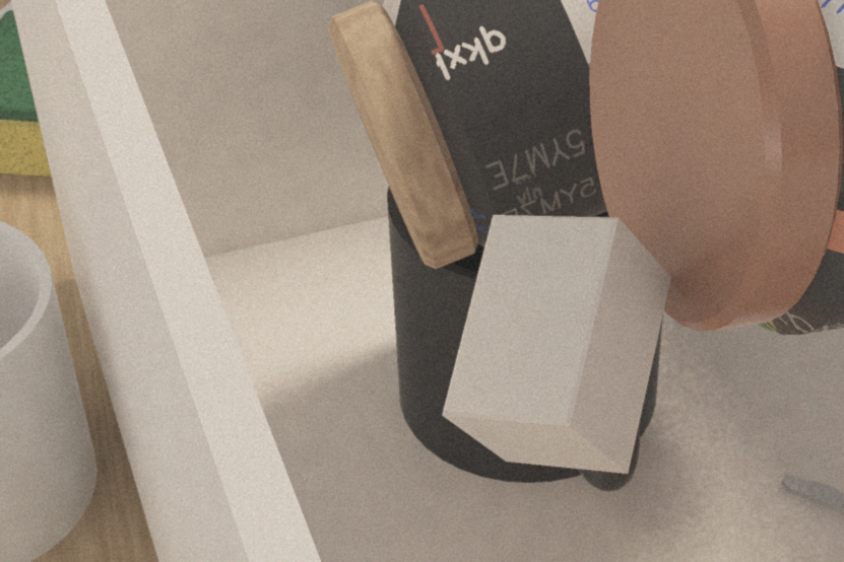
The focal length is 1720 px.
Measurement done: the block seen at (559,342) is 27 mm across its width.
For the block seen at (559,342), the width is 27 mm.
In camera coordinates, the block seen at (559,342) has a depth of 225 mm.
